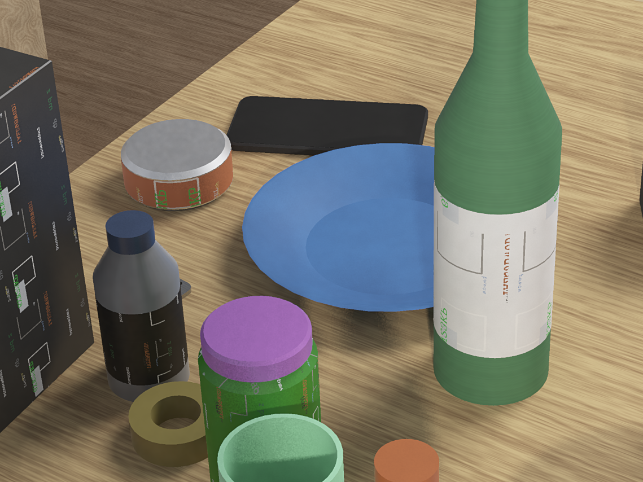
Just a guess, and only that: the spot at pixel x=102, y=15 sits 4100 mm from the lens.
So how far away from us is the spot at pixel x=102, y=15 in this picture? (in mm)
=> approx. 2971 mm
